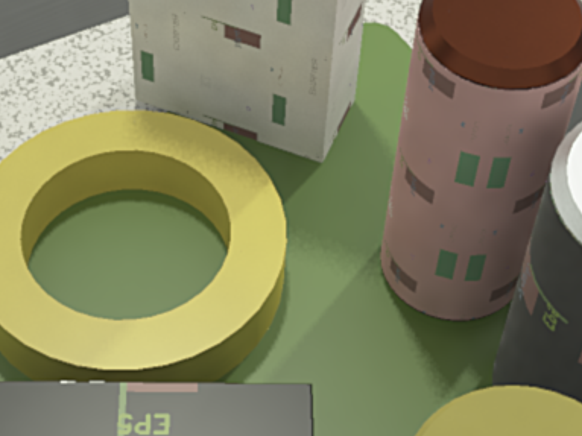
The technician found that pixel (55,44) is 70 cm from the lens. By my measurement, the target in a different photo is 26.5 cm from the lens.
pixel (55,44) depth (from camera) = 70 cm
